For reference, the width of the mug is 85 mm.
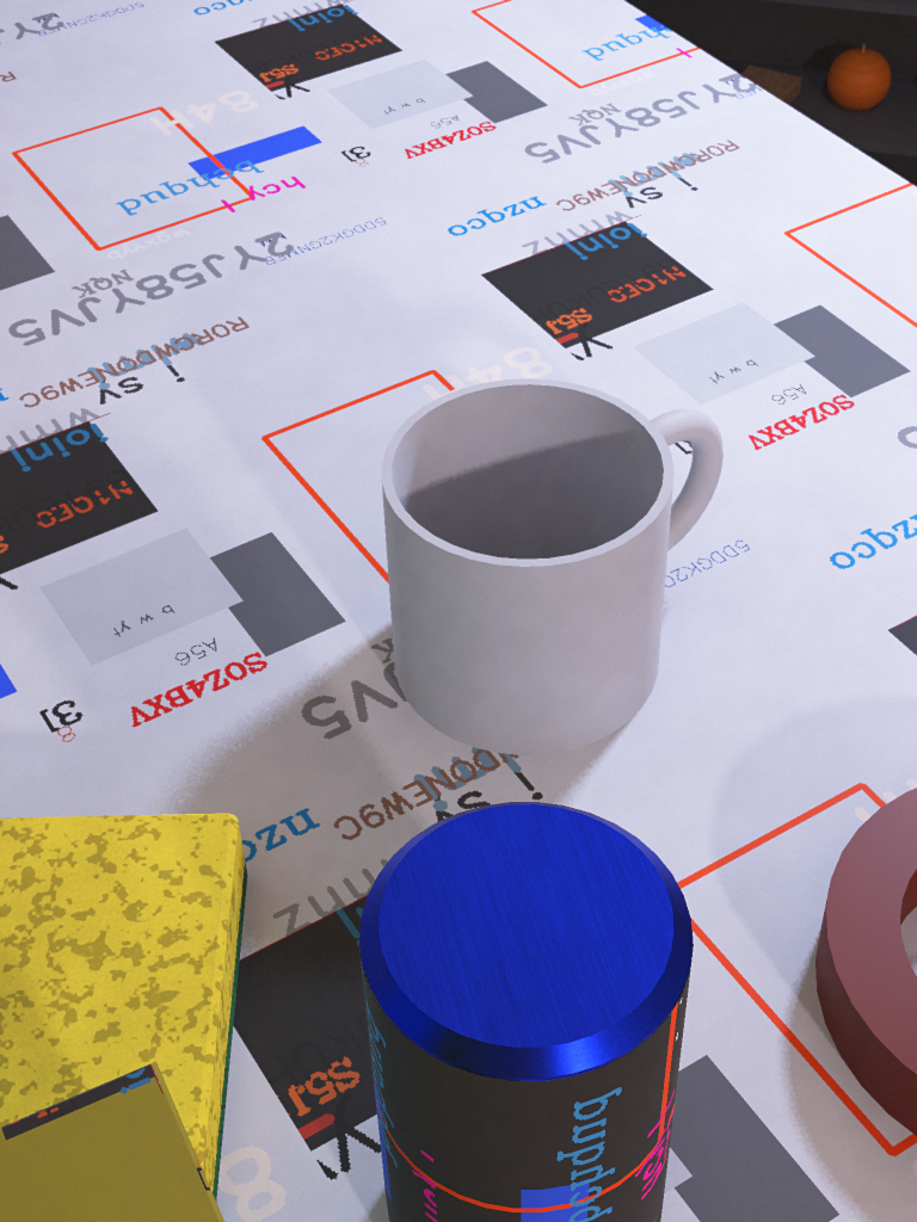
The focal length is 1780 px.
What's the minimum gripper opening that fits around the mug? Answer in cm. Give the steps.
True span = 8.5 cm (from the question)
Answer: 8.5 cm
